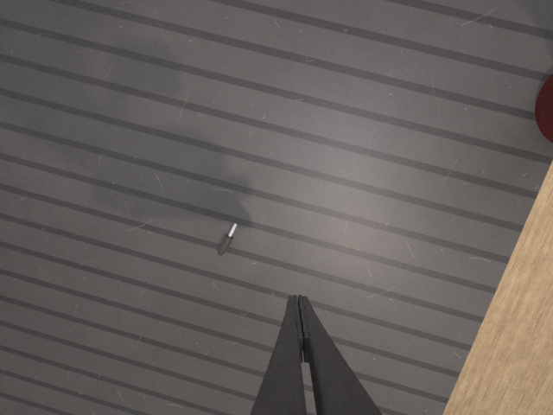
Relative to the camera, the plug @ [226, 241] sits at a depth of 0.244 m.
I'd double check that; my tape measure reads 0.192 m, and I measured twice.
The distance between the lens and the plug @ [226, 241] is 0.192 m.
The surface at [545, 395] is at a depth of 0.748 m.
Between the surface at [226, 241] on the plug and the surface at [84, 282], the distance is 0.163 m.
